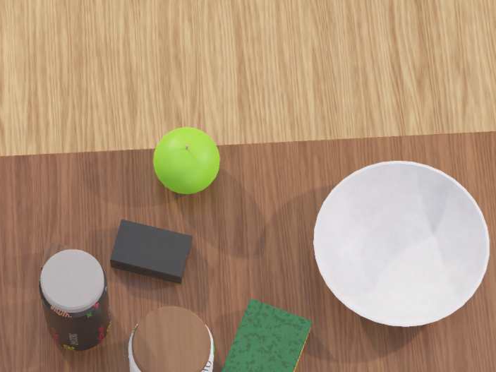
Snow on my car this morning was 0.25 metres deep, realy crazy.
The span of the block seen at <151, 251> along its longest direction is 0.08 metres.
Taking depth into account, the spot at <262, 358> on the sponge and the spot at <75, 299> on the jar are 0.23 metres apart.
